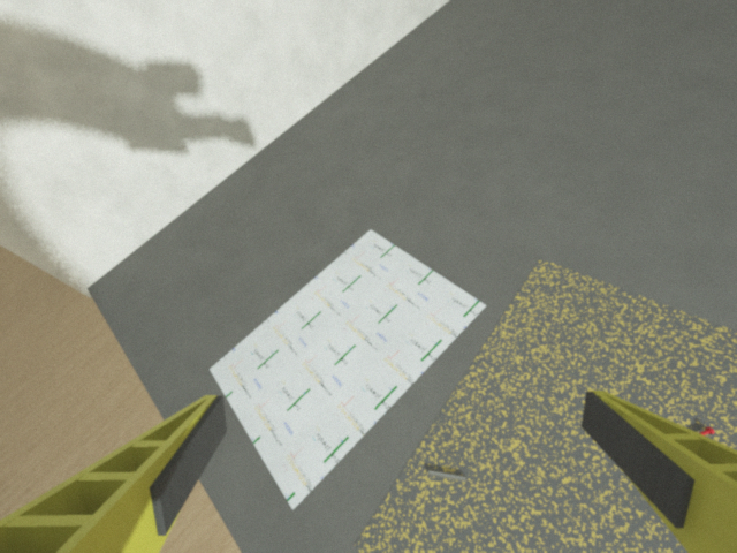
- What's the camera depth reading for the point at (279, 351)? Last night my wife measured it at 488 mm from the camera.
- From what you told me, 488 mm.
